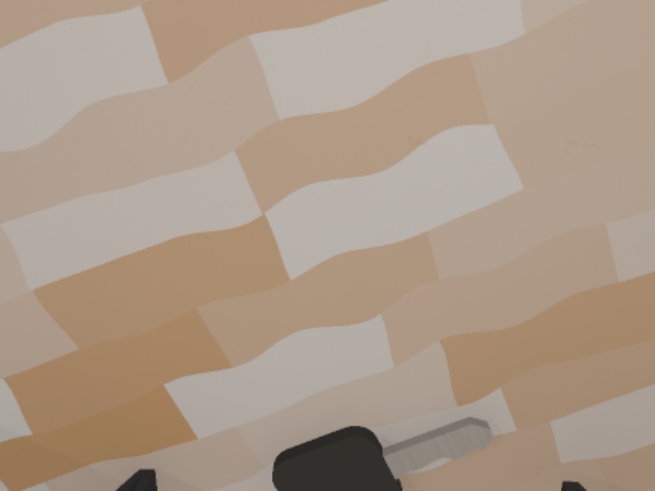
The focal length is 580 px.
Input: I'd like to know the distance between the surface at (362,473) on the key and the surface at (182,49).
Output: 9cm
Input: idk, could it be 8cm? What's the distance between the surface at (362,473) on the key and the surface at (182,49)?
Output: 9cm
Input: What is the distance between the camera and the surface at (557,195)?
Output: 10cm
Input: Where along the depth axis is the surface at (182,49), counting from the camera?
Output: 9cm
